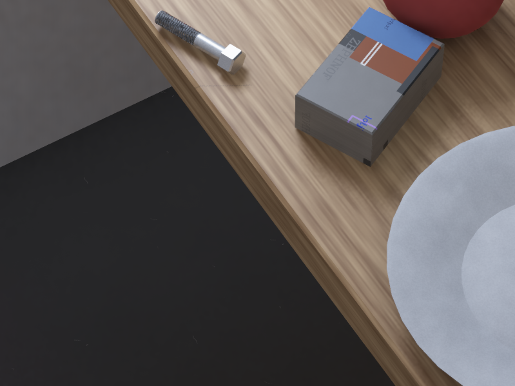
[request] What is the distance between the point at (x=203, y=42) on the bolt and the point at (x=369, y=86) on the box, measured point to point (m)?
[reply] around 0.094 meters
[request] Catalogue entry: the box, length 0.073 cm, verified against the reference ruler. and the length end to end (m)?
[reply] 0.073 cm can't be right. It looks like about 0.073 meters.
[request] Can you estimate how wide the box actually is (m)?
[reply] around 0.05 meters
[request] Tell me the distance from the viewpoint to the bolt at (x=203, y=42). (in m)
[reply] around 0.975 meters
